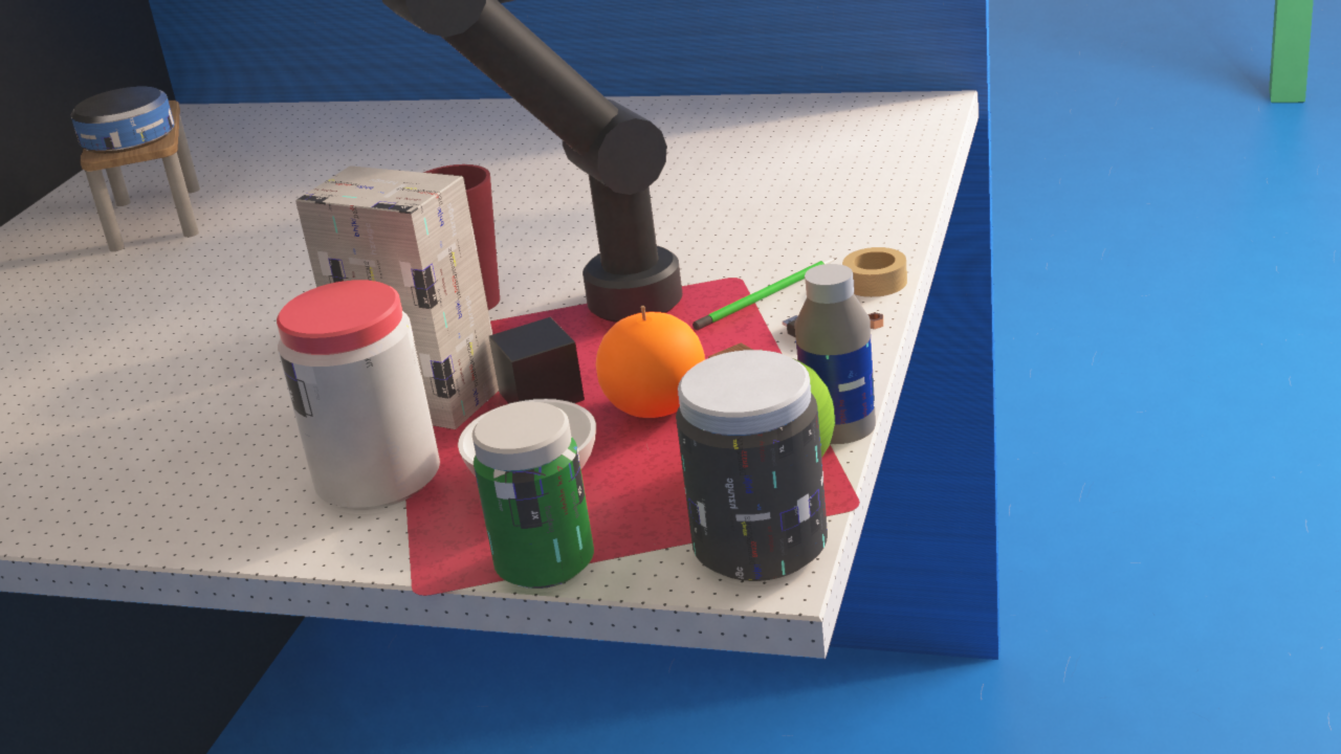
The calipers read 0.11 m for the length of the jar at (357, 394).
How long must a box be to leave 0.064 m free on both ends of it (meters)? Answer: 0.238
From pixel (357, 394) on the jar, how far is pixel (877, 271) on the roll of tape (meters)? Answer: 0.32
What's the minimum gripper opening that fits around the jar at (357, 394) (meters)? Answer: 0.062
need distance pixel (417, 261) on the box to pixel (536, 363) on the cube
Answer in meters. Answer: 0.084
